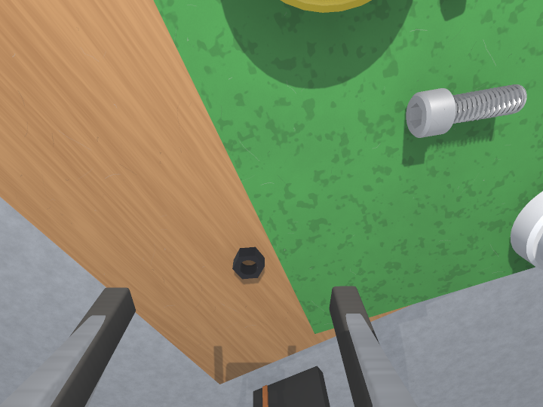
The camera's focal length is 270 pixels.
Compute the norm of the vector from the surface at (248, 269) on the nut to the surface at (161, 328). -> 0.13m
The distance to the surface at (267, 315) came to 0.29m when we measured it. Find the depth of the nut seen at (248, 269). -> 0.254m
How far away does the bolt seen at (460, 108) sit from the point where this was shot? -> 0.18m
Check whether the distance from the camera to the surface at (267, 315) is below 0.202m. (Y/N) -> N
